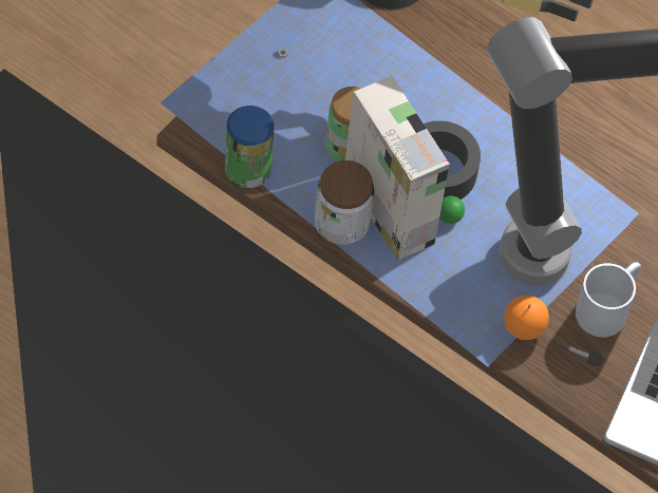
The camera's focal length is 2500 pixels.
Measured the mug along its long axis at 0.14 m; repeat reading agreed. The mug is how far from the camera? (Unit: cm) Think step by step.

Real size ~ 14.0 cm (your figure)
Opposite edges: (595, 334), (615, 265)
Size in the image = sqrt((615 - 595)**2 + (334 - 265)**2) = 72 px
Distance = focal length * real size / size in the image = 2500 * 14.0 / 72 = 486.1 cm
